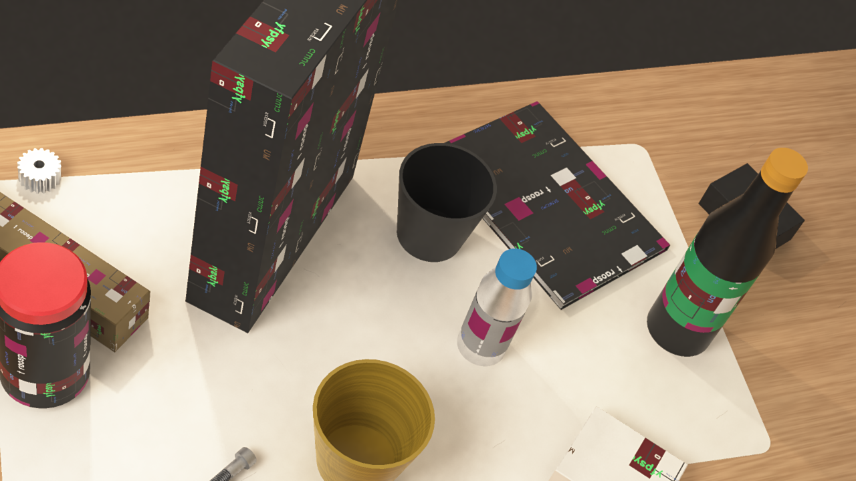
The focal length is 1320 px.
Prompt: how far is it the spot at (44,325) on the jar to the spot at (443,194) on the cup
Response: I'd say 39.6 cm.

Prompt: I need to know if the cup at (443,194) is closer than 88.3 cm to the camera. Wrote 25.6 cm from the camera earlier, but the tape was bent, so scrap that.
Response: No

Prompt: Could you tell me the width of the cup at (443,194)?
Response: Somewhere near 8.1 cm.

